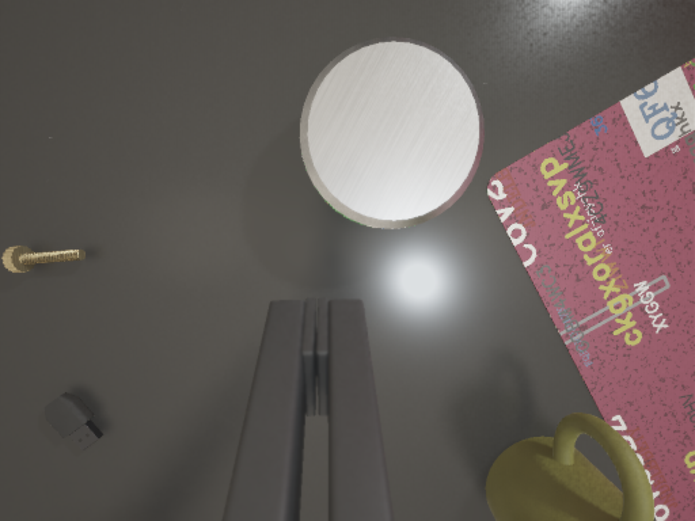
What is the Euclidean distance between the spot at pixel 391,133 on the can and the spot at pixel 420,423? 16.7 cm.
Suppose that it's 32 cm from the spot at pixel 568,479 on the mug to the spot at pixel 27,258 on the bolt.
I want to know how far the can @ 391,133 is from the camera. 15.8 cm.
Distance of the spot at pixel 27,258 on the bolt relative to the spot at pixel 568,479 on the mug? 32 cm.
